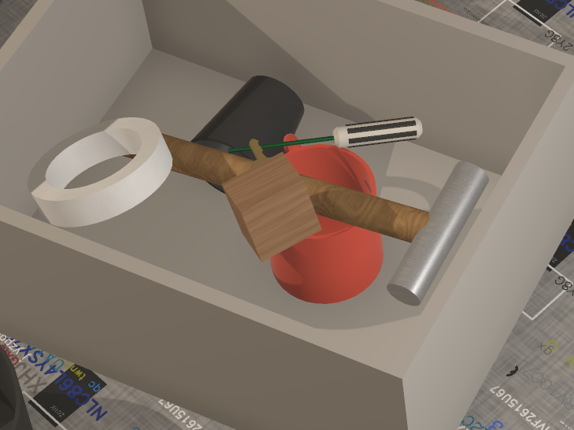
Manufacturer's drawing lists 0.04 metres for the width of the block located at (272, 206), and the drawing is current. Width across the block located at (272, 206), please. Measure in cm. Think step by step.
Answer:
Actual size ≈ 4.0 cm (as stated)
No estimate is needed, so the answer is 4.0 cm.
